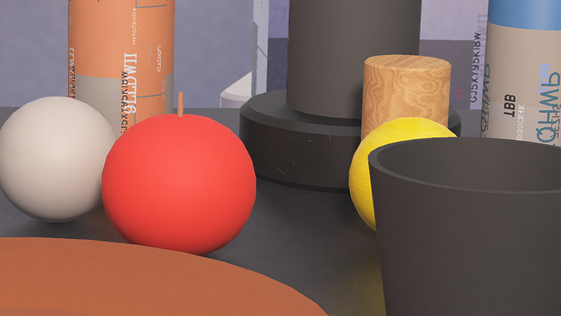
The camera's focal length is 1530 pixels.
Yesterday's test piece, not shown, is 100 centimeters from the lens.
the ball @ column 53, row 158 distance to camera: 67.7 centimeters
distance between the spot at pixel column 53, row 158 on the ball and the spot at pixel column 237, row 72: 269.6 centimeters
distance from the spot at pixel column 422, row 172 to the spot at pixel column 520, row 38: 21.2 centimeters
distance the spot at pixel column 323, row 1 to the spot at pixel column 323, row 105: 5.4 centimeters
